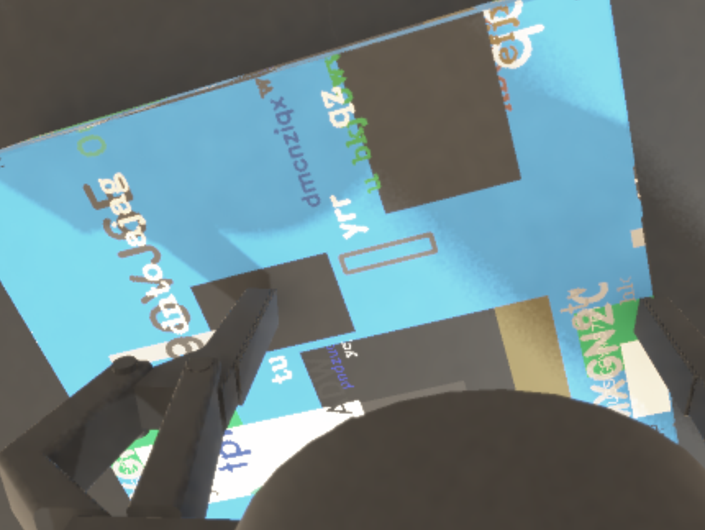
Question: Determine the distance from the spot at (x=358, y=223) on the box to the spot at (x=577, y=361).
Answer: 72 mm.

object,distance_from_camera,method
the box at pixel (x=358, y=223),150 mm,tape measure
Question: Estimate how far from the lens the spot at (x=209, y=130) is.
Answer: 145 mm.

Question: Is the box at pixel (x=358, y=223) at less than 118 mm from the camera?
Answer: No.

